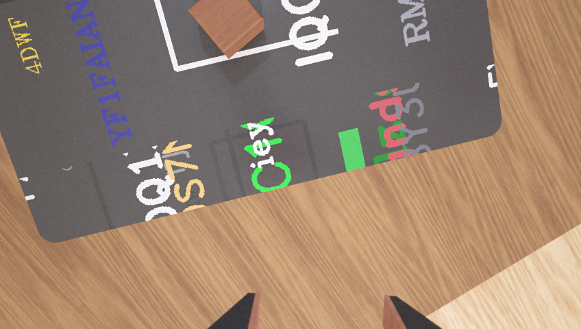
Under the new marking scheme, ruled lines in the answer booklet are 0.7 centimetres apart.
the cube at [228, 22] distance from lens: 20.3 centimetres.
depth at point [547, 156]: 26.1 centimetres.
